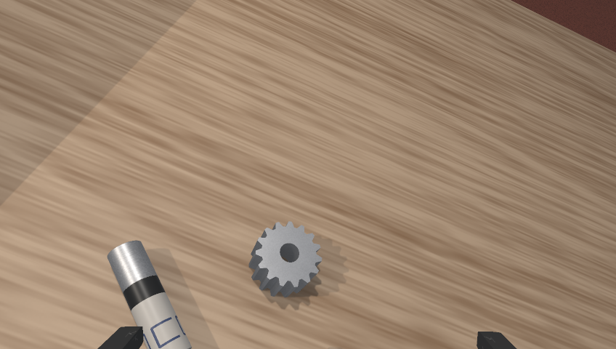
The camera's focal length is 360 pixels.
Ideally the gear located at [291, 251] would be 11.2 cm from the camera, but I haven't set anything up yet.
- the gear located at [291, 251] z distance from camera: 22.7 cm
